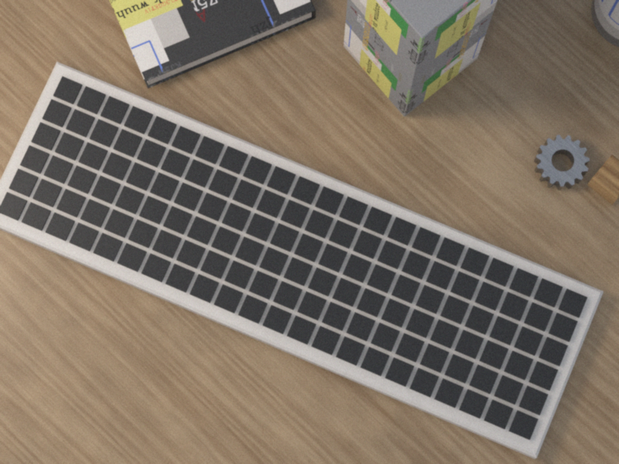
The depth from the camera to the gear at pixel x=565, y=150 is 4.1 feet.
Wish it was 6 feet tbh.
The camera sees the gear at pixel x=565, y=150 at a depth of 4.1 feet.
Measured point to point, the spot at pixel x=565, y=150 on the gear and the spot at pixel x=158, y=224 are 1 foot apart.
